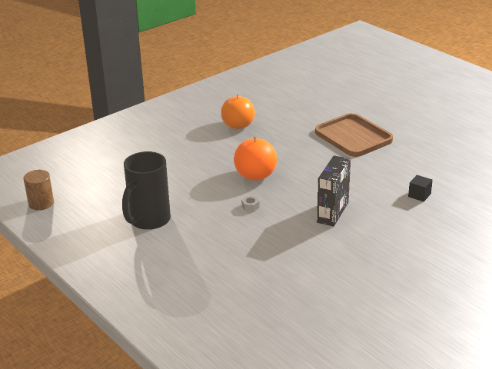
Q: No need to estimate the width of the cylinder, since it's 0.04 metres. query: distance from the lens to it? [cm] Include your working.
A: Physical span: about 4.0 cm (given)
Edge pixels: (26, 192), (51, 187)
Apparent span = sqrt((51 - 26)^2 + (192 - 187)^2) = 25 px
Focal length: about 880 px
Distance = focal length * physical span / apparent span = 880 * 4.0 / 25 = 140.8 cm
